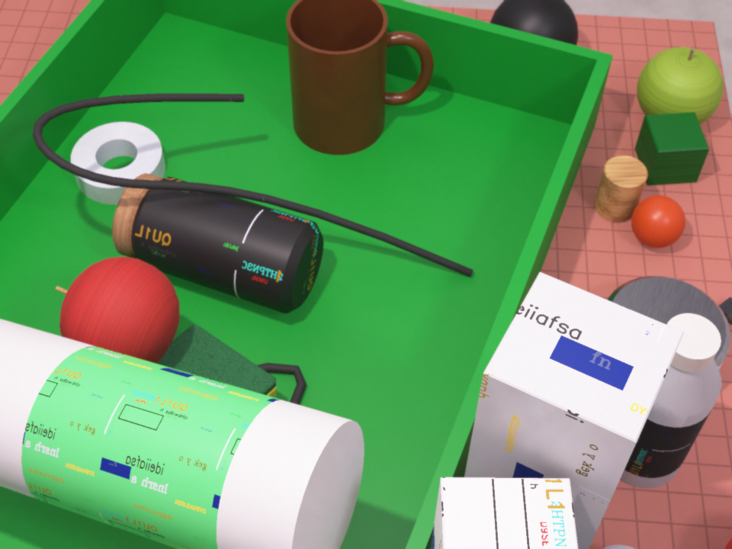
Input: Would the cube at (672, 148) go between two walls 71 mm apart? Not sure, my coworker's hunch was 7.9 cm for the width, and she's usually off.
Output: yes
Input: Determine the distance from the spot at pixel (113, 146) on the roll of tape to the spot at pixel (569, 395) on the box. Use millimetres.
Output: 486 mm
